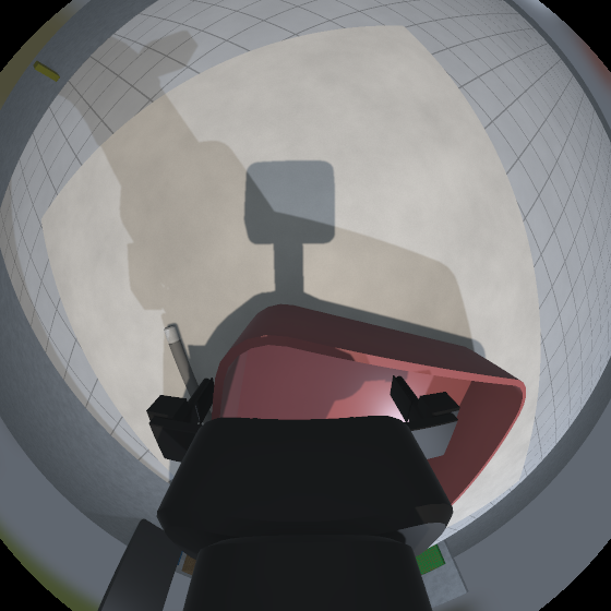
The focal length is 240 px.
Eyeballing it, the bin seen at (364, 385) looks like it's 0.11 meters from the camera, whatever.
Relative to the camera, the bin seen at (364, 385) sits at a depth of 0.16 meters.
